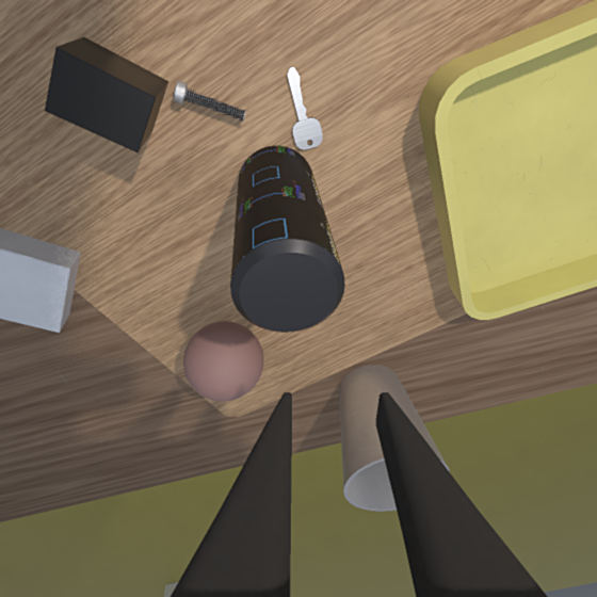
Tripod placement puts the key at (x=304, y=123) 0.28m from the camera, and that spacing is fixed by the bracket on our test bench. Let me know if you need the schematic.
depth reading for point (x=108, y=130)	0.233m.
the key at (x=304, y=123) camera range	0.28m.
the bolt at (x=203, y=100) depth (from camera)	0.261m.
